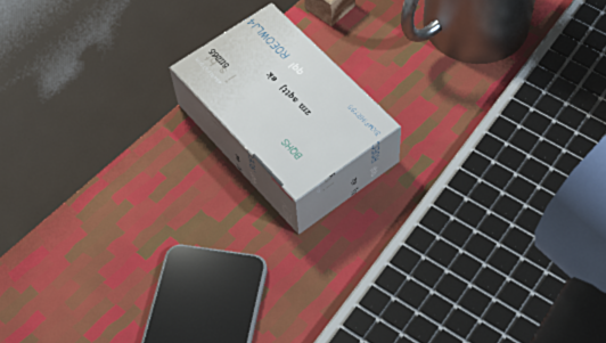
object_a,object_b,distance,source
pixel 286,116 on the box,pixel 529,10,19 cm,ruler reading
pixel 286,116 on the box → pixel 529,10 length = 19 cm
